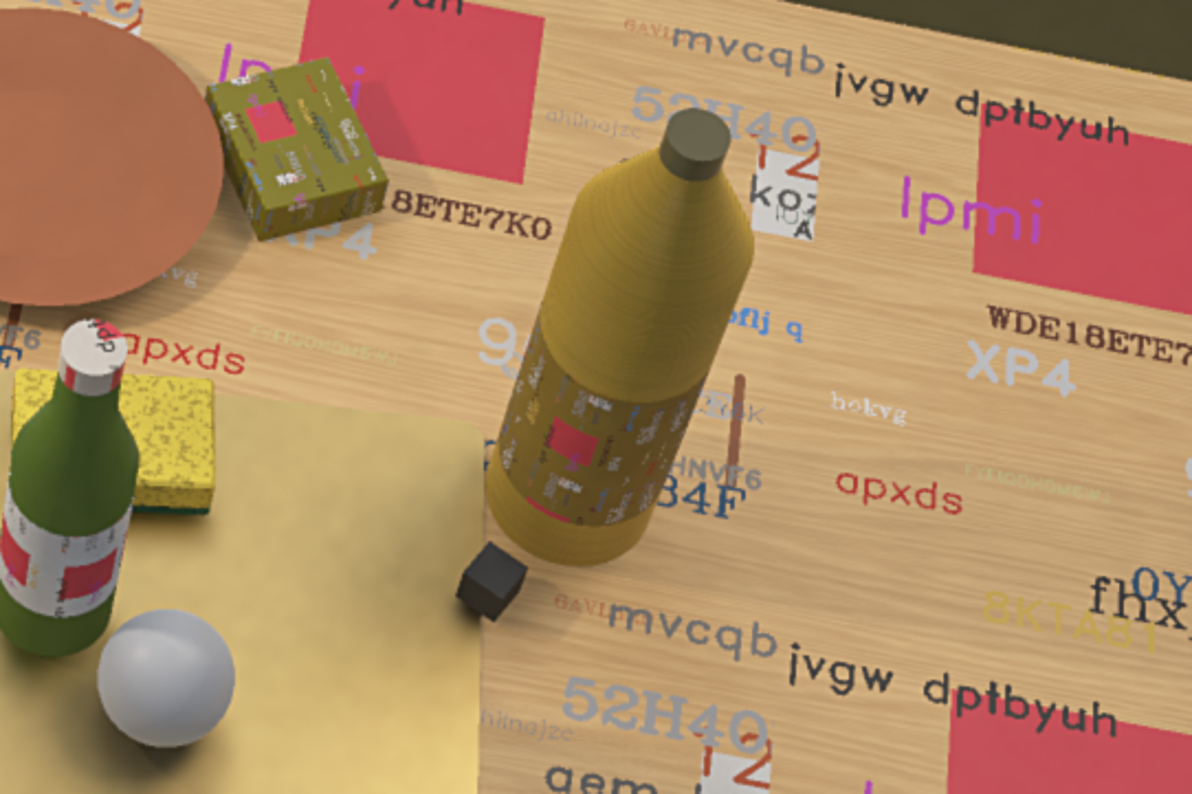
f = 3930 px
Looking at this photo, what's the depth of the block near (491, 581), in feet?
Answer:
6.4 feet
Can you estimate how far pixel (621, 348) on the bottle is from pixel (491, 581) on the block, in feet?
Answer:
0.6 feet
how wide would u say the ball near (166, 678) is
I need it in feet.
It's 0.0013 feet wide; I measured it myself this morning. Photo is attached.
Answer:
0.0013 feet can't be right. It looks like about 0.2 feet.
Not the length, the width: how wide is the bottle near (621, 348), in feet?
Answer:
0.3 feet
